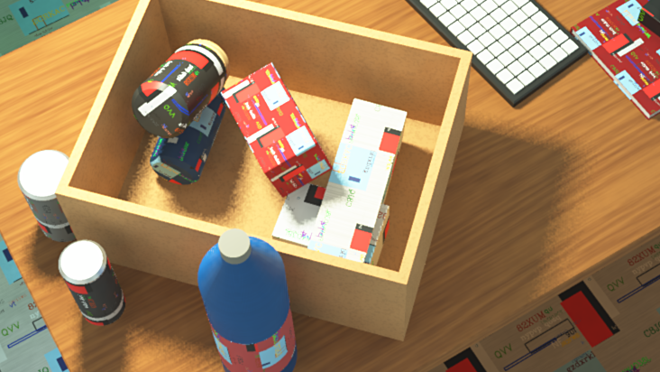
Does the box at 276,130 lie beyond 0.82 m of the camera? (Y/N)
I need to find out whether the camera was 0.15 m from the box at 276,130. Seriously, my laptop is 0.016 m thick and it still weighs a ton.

Y

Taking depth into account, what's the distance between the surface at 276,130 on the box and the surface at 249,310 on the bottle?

0.27 m

